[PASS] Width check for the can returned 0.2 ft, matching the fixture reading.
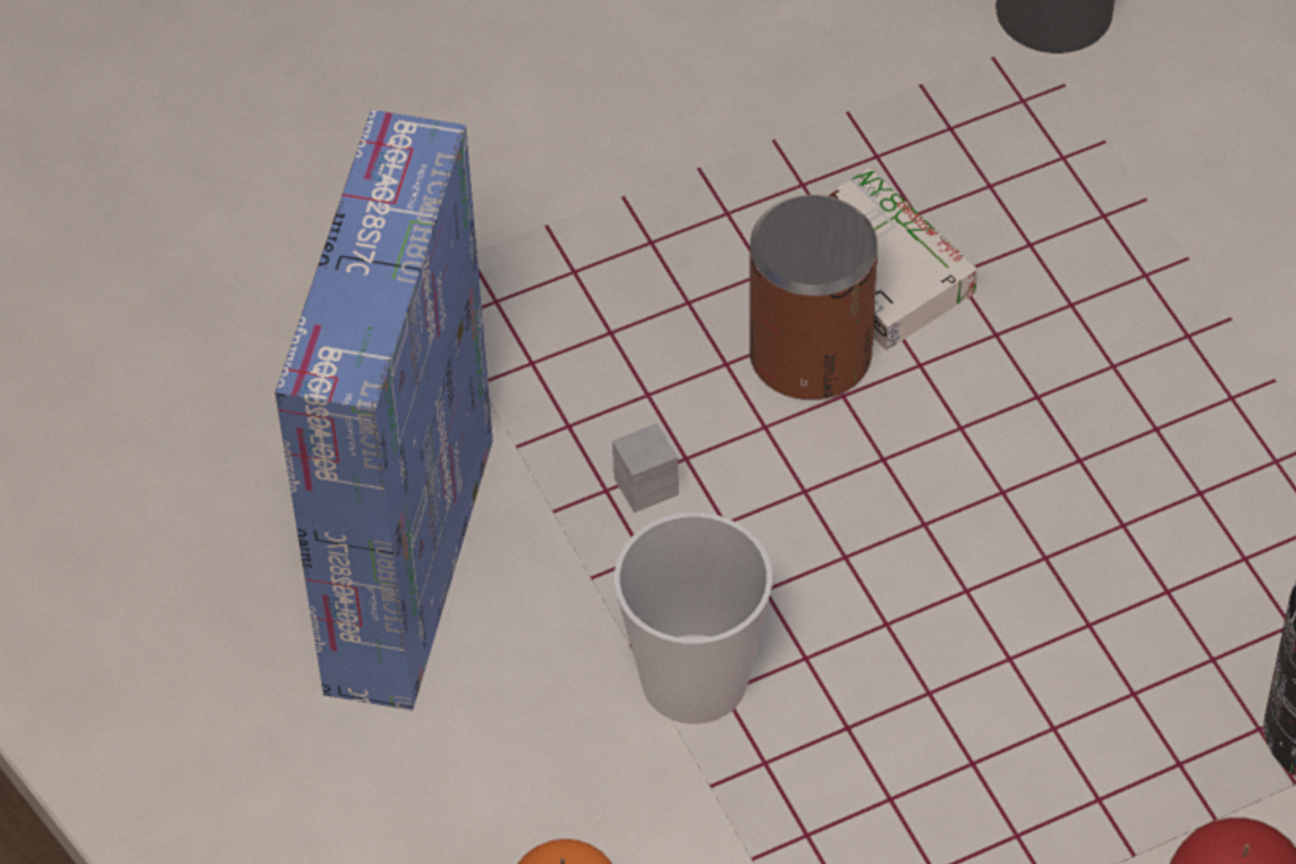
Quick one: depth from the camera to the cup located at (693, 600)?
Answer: about 6.2 ft
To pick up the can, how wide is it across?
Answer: 0.2 ft
